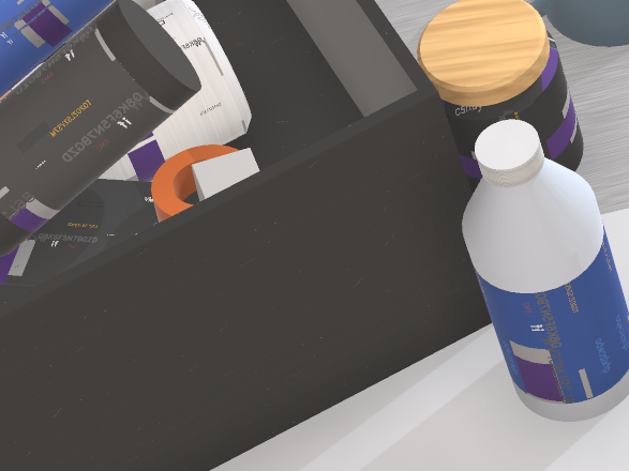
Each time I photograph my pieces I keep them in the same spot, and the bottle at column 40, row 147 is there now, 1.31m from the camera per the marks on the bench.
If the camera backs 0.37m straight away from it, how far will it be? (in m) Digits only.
1.68
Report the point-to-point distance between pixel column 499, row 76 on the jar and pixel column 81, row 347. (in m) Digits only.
0.2
